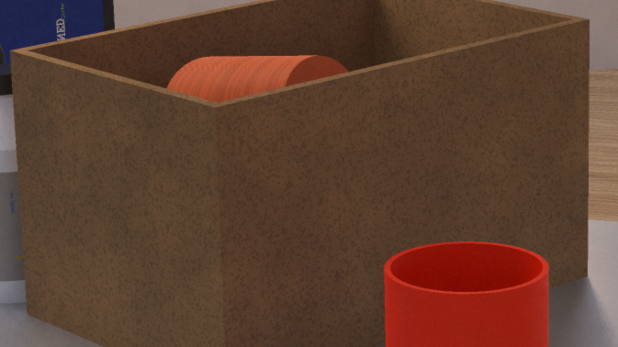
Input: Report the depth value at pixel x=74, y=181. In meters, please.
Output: 1.36m
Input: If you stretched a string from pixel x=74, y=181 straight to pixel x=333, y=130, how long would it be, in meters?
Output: 0.17m
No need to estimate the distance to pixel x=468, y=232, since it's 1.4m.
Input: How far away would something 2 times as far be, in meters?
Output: 2.8m
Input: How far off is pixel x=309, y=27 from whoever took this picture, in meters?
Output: 1.54m
